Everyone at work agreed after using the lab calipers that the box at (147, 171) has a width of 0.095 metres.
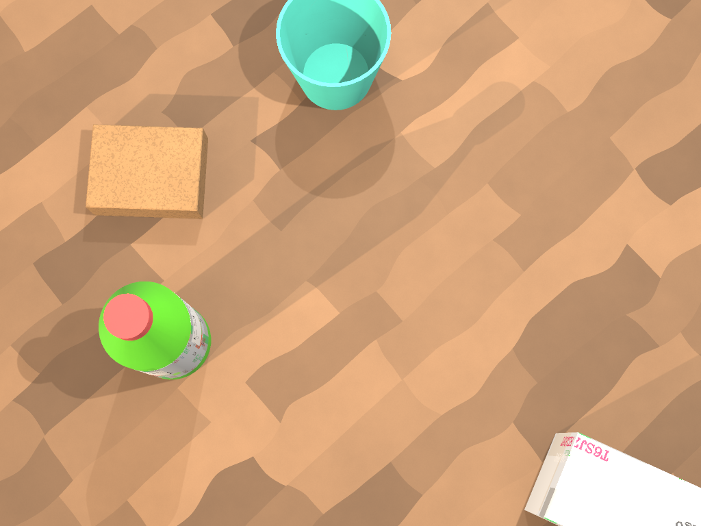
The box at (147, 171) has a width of 0.095 metres.
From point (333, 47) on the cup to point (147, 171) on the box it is 0.194 metres.
